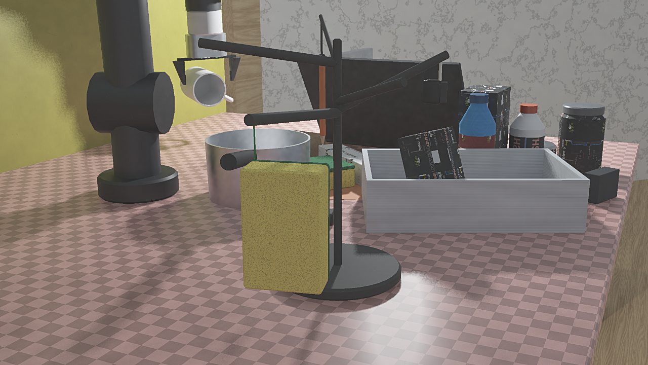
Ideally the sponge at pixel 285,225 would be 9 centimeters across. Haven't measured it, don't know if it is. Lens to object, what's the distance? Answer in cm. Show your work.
Physical size ≈ 7.9 cm
Edge pixels: (241, 227), (329, 227)
Size in pixels = 329 - 241 = 88 px
Focal length ≈ 710 px
Depth = focal length × physical size / size in pixels = 710 × 7.9 / 88 = 63.7 cm
